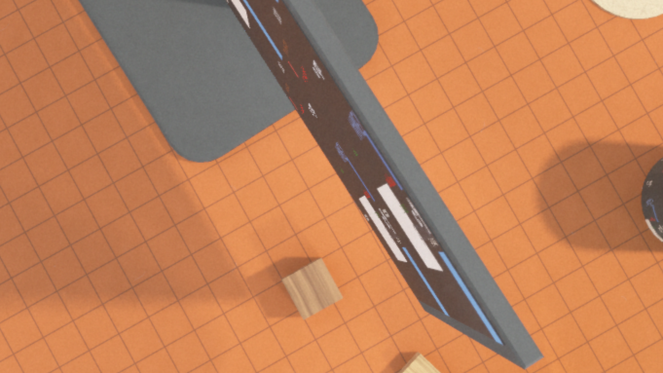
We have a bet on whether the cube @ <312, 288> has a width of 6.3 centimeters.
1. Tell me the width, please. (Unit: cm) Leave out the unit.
3
